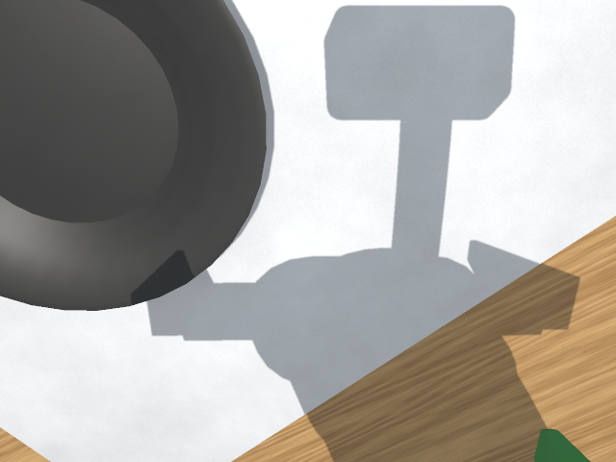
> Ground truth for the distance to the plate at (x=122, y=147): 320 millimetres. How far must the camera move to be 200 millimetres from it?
120 millimetres
